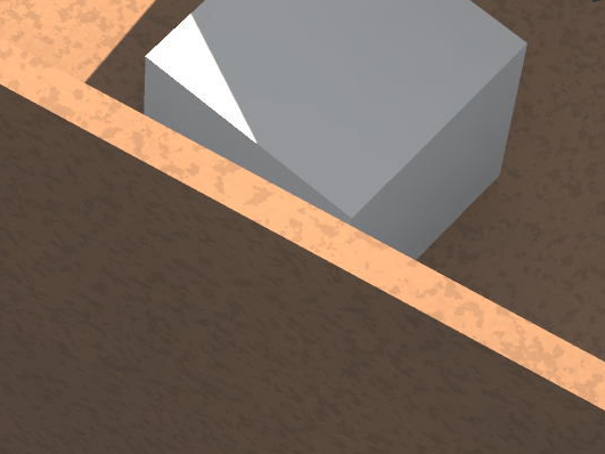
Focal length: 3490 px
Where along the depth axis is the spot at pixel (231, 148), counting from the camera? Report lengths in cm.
Around 43.5 cm
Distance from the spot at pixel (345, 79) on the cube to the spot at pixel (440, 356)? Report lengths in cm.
Around 10.8 cm
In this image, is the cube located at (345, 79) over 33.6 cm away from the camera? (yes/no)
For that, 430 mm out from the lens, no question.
Yes
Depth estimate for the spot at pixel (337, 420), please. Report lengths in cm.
Around 35.1 cm
